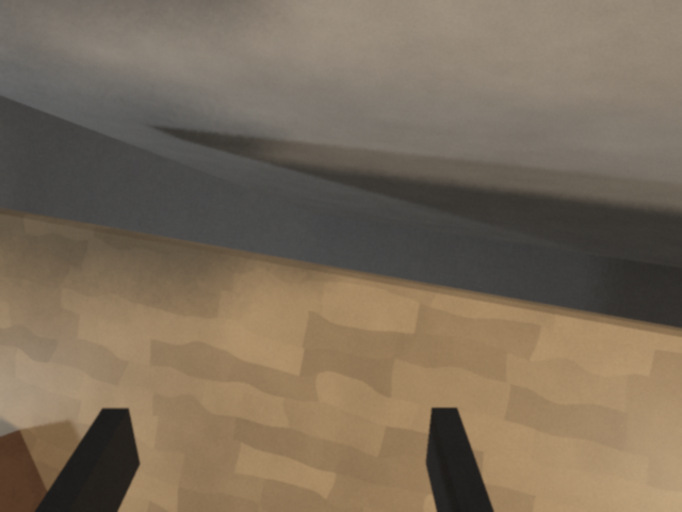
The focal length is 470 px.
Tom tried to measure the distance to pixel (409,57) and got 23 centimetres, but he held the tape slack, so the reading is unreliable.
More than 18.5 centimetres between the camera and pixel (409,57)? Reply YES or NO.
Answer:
NO
